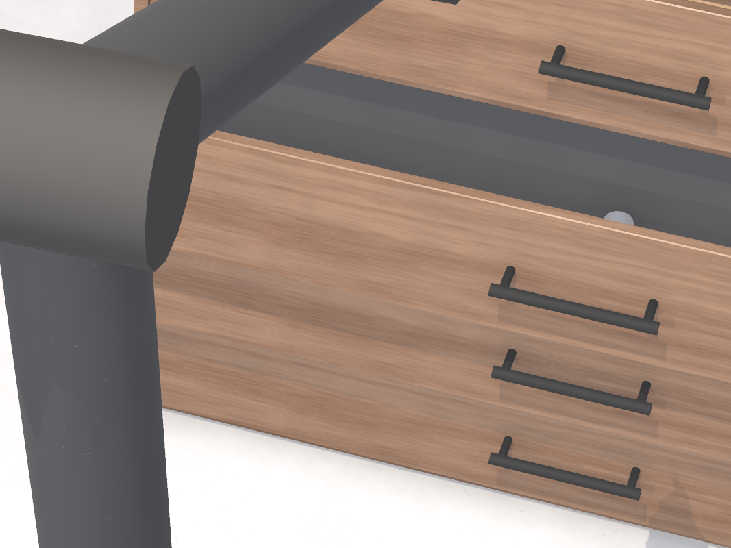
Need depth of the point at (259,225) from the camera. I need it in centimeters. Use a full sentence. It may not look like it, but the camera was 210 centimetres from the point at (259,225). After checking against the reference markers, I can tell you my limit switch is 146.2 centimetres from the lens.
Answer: The point at (259,225) has a depth from the camera of 210 centimetres.
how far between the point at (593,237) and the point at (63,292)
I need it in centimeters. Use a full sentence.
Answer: The distance from the point at (593,237) to the point at (63,292) is 132.8 centimetres.
